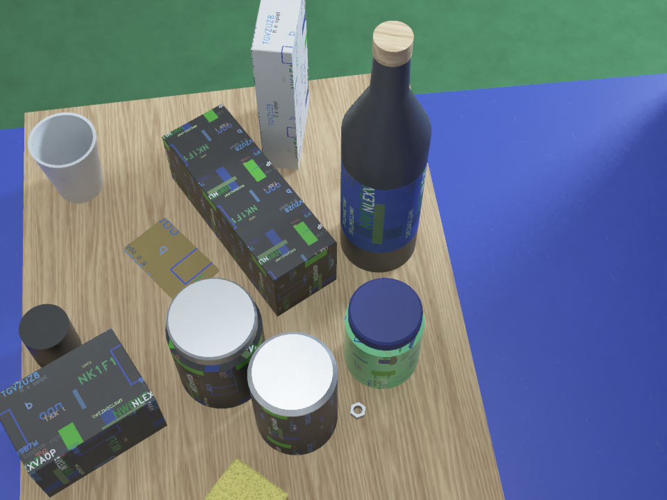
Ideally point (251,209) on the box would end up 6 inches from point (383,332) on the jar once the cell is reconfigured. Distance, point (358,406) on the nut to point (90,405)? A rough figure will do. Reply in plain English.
My estimate is 9 inches.
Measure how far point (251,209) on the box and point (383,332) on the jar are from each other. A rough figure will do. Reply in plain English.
I get 7 inches.
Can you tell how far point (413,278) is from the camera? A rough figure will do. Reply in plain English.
I'd say 38 inches.
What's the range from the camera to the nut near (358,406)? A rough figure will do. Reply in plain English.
The depth is 35 inches.
